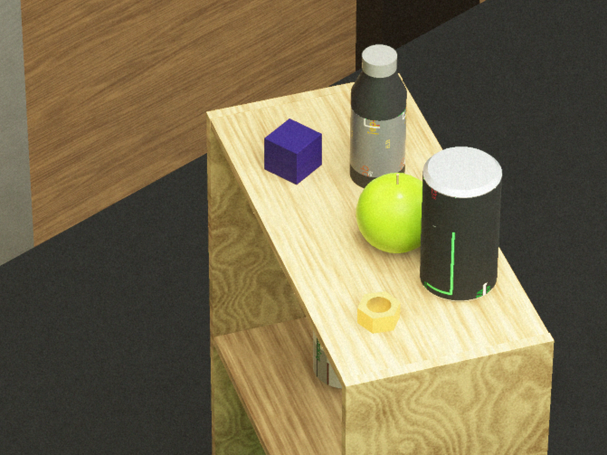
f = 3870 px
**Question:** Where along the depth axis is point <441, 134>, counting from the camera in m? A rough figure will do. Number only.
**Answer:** 4.3

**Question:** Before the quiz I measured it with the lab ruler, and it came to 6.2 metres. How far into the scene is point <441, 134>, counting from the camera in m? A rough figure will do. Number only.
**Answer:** 6.2

